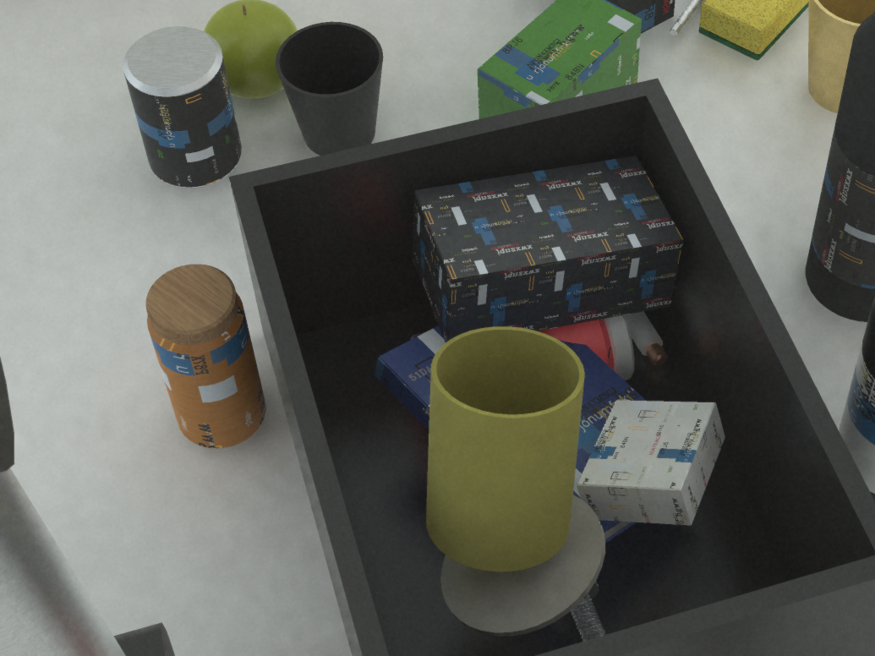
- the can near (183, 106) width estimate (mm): 71
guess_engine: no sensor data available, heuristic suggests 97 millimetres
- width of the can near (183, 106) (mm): 71
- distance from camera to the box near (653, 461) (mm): 1007
